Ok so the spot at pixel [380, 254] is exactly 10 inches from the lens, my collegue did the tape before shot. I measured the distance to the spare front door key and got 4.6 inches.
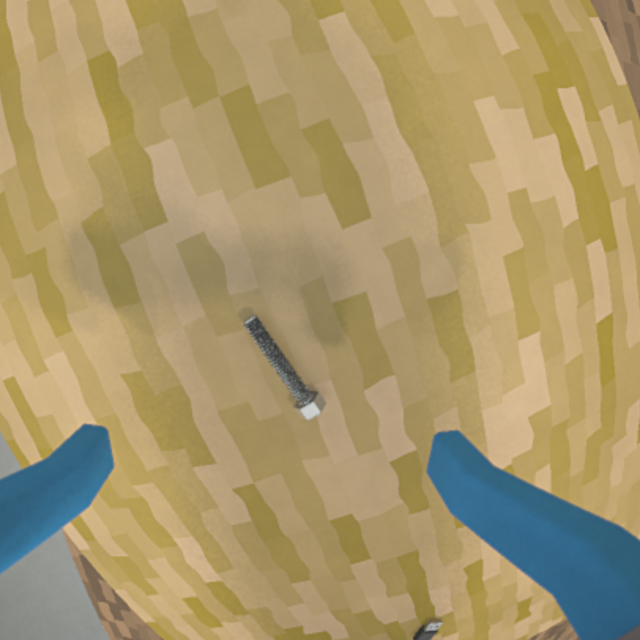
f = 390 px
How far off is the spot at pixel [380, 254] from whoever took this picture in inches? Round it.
10 inches
